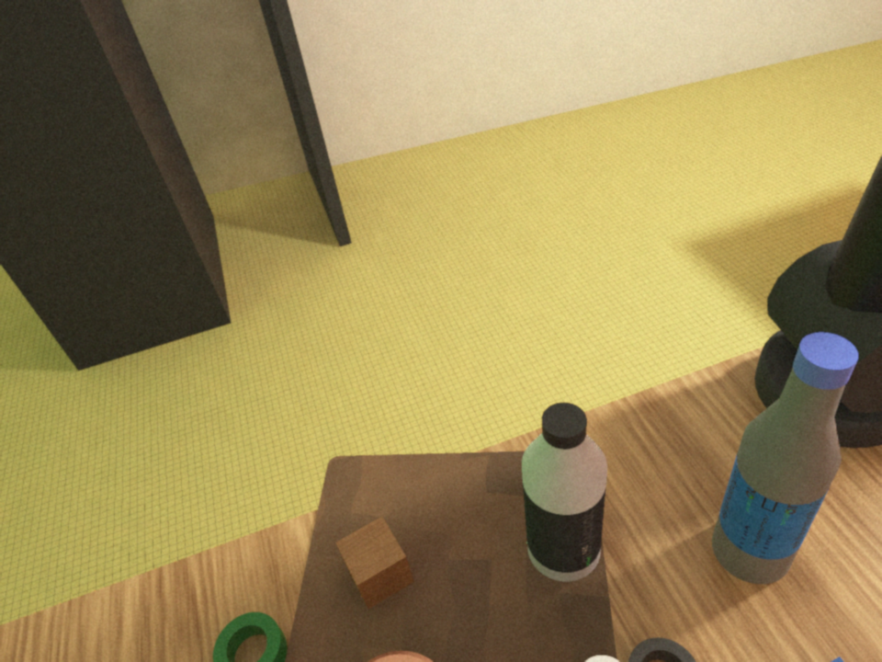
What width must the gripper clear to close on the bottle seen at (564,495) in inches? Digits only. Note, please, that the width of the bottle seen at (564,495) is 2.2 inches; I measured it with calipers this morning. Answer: 2.2
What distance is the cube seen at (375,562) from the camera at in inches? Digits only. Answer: 20.5
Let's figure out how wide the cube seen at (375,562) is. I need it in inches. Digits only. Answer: 1.7
